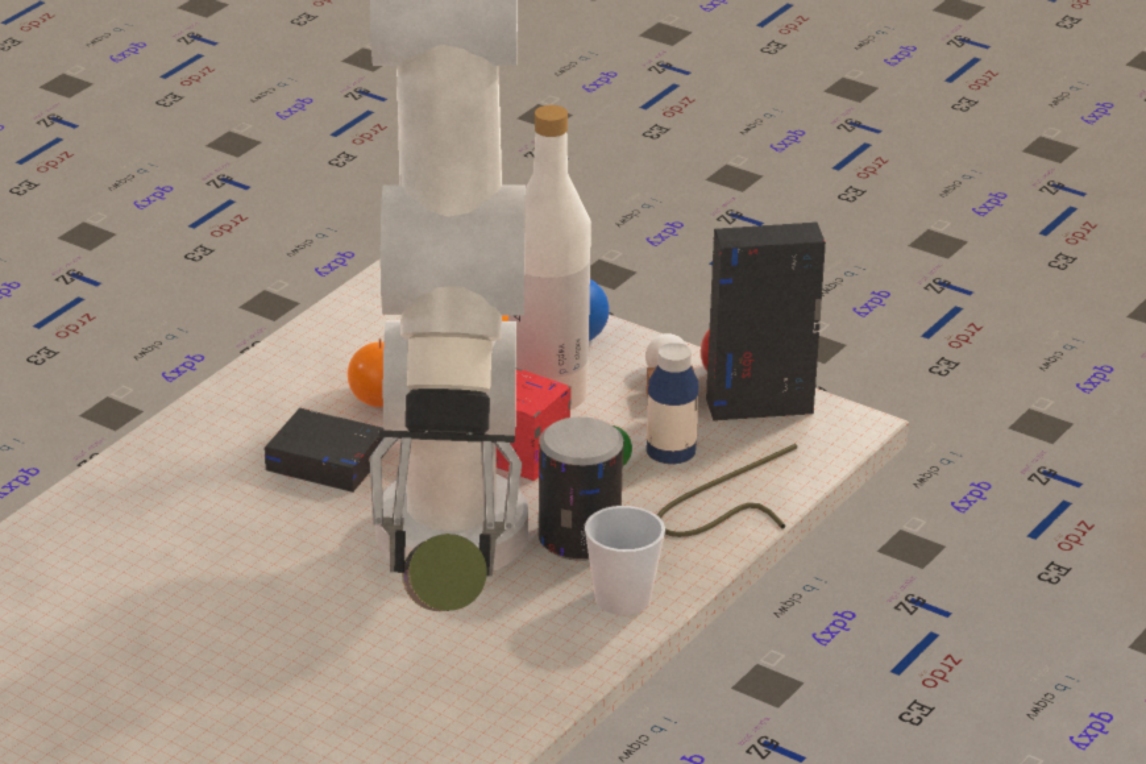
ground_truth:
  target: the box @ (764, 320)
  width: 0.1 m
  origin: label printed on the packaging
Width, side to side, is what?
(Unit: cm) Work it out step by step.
Real span = 10.0 cm (given)
So the width is 10.0 cm.
